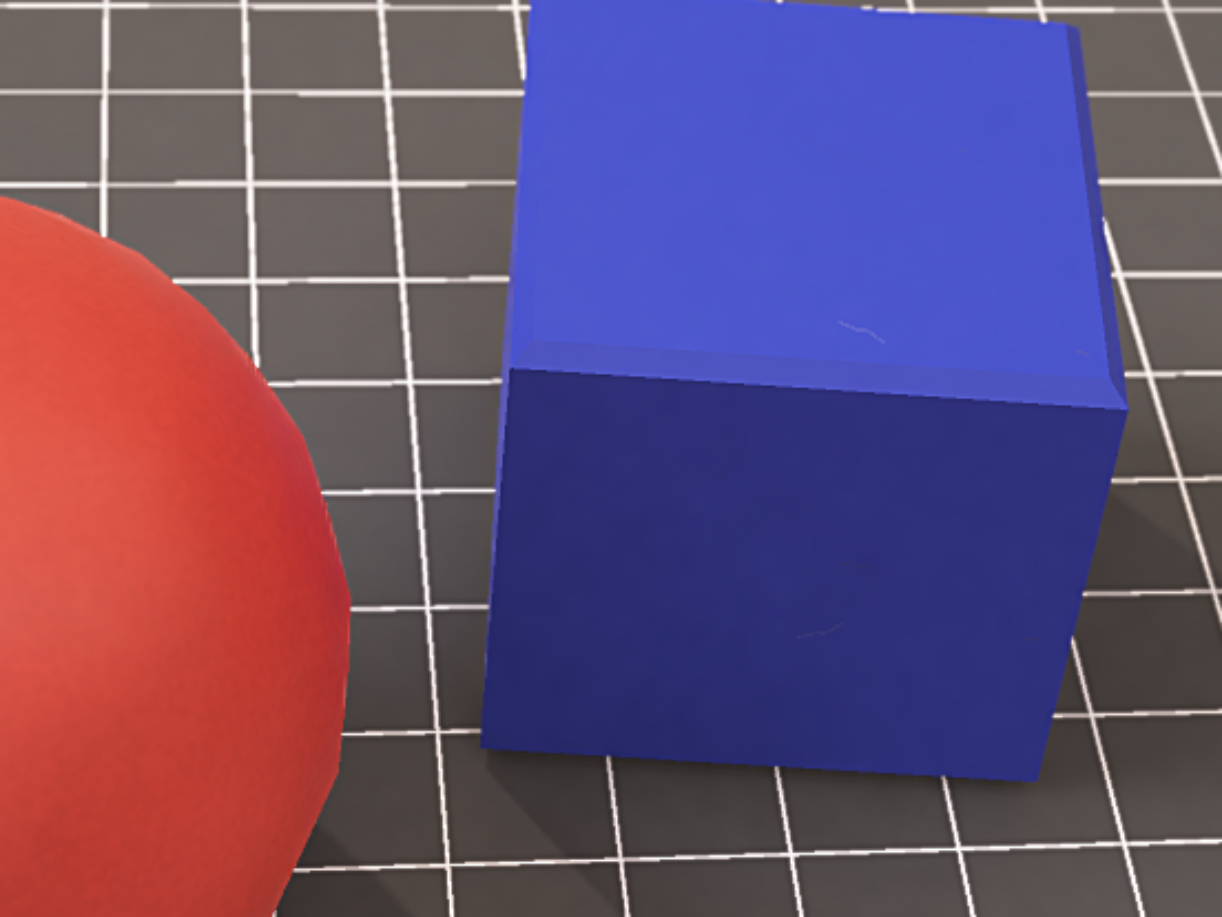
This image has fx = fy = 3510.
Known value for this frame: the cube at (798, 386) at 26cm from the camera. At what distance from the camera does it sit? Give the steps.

Distance ≈ 26.0 cm (your figure)
Answer: 26.0 cm
